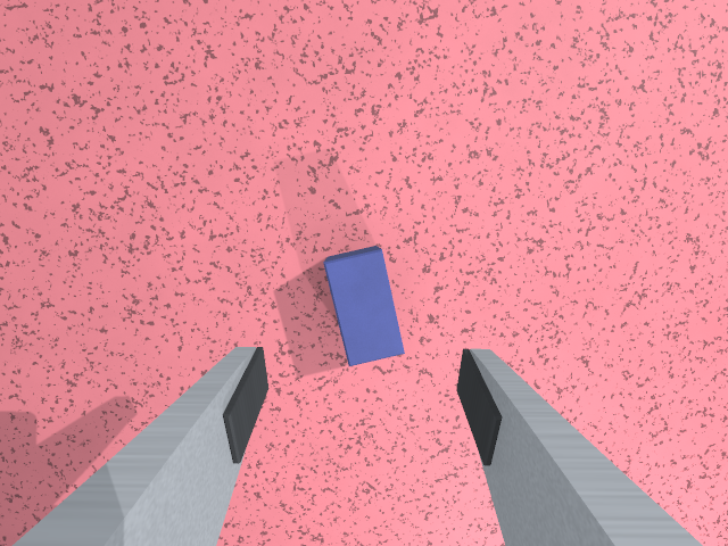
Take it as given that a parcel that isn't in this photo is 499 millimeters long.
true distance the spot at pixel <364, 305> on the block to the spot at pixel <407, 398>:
104 millimeters
